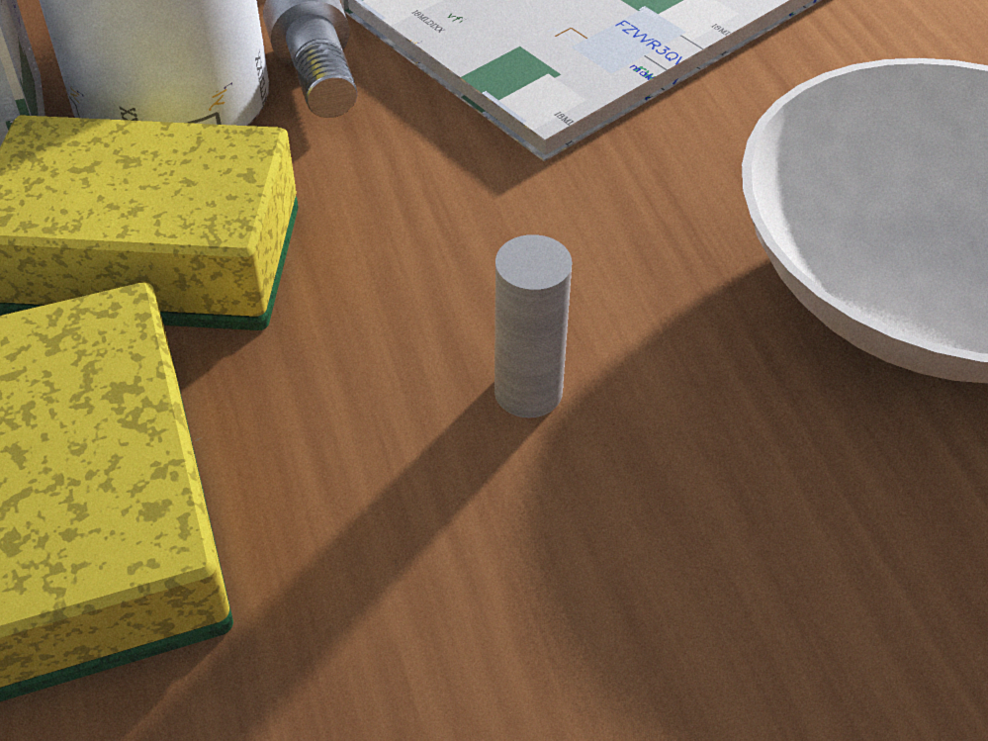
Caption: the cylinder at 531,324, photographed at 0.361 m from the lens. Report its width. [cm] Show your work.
Distance = 36.1 cm (from the question)
Edge pixels: (494, 325), (567, 326)
Span in the image = √((567 - 494)² + (326 - 325)²) = 73 px
Focal length ≈ 1270 px
Real span = distance · span in the image / focal length = 36.1 · 73 / 1270 = 2.1 cm
